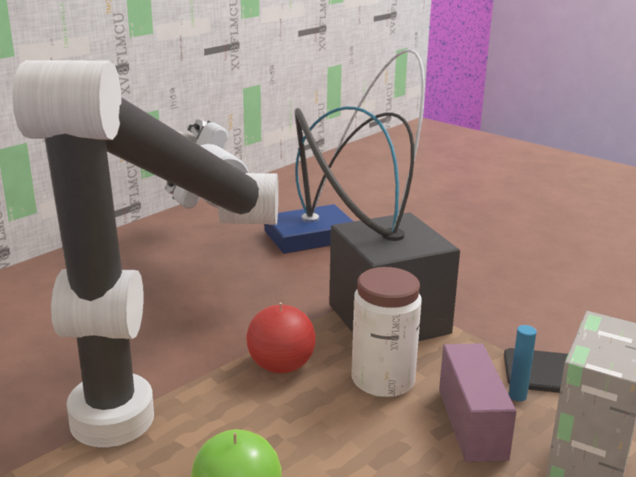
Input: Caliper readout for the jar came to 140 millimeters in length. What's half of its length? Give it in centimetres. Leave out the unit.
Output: 7
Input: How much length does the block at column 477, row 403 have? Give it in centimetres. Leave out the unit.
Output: 12.3
